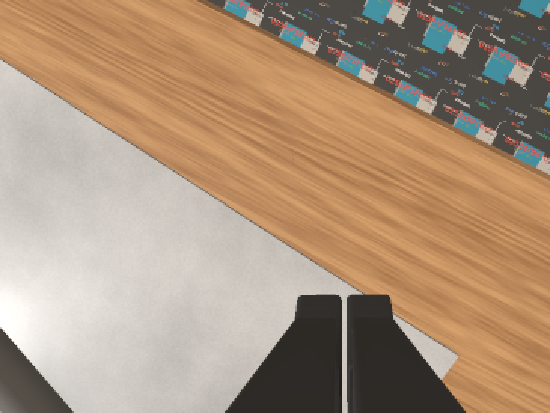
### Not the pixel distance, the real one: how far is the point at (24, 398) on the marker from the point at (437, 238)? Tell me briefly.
Estimated: 175 mm.

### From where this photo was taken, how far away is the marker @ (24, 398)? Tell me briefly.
The marker @ (24, 398) sits about 196 mm away.

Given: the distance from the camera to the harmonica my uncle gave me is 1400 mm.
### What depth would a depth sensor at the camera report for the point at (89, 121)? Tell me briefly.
Approximately 196 mm.

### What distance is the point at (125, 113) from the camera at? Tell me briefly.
Close to 193 mm.

